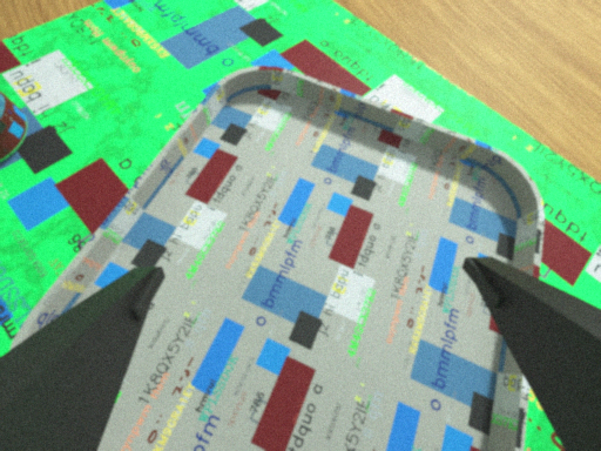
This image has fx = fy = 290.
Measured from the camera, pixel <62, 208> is 0.191 m away.
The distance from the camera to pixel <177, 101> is 0.234 m.
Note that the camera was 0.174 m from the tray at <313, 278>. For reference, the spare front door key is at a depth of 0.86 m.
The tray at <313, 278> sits 0.174 m from the camera.
